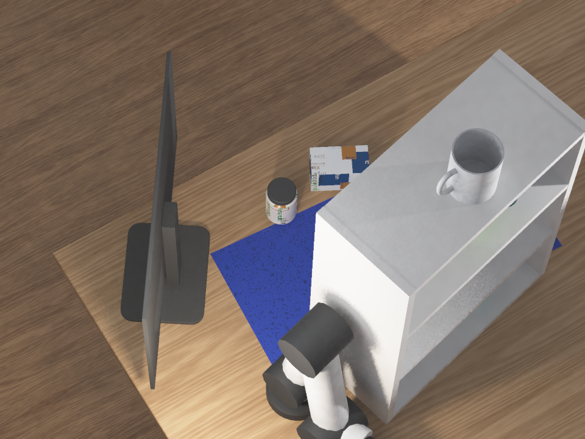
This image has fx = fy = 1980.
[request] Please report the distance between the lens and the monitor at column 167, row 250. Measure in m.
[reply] 3.89
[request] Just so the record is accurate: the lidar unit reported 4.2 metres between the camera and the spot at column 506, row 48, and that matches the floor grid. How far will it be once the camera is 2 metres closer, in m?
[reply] 2.2
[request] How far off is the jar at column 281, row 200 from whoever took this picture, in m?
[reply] 3.92
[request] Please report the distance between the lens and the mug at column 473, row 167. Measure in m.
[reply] 3.38
